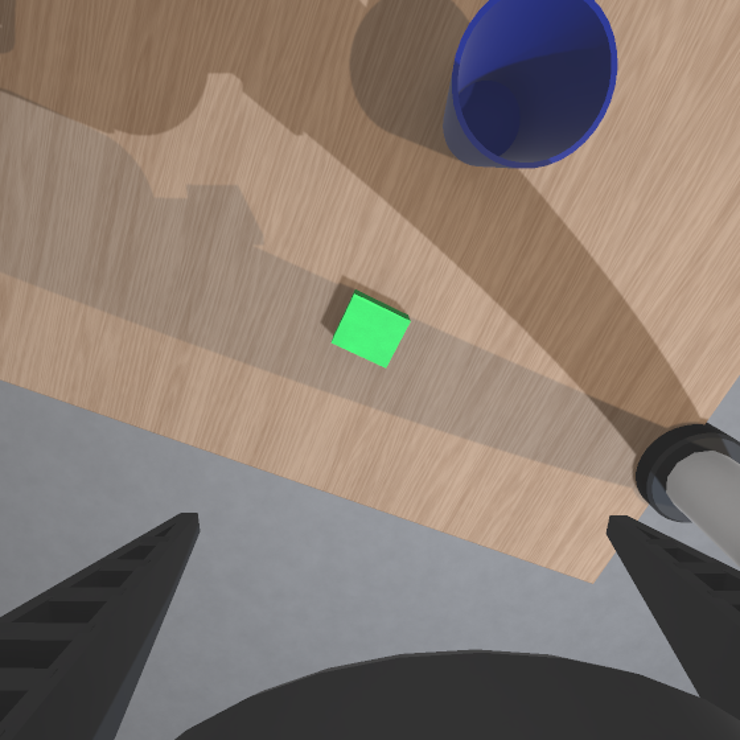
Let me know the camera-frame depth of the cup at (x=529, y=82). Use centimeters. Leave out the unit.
28.8

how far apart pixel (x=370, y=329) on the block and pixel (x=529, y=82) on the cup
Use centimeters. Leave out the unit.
19.2

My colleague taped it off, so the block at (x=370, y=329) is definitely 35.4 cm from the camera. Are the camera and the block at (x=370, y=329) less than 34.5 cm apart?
No

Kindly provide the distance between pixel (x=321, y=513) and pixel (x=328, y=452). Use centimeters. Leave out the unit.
96.5

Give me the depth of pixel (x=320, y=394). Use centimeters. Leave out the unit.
39.8

